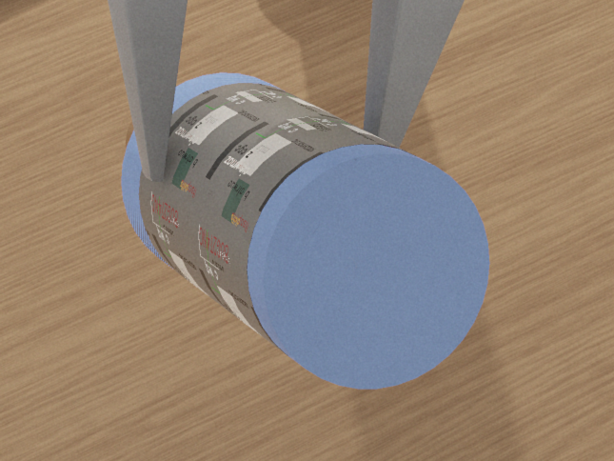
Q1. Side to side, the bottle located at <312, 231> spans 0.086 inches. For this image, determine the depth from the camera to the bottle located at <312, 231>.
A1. Around 33 inches.

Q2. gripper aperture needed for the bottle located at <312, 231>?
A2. 0.086 inches can't be right. It looks like about 3 inches.

